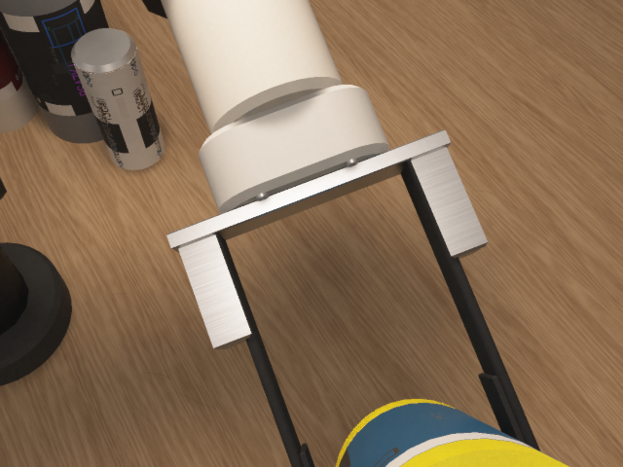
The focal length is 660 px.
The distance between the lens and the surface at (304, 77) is 22.8 cm.
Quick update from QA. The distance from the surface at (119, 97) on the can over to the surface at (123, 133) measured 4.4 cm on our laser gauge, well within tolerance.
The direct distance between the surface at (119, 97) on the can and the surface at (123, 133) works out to 4.4 cm.
